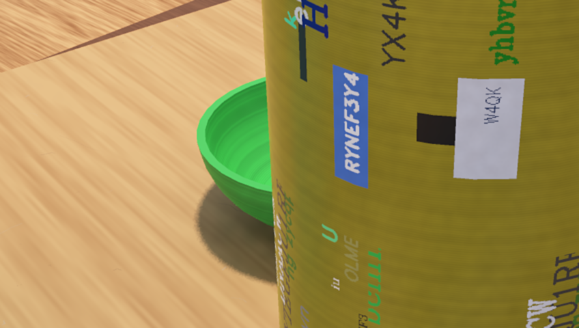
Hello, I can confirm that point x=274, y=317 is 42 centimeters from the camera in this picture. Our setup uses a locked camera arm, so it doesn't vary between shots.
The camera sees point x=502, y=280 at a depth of 25.5 centimeters.
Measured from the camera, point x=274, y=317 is 42 centimeters away.
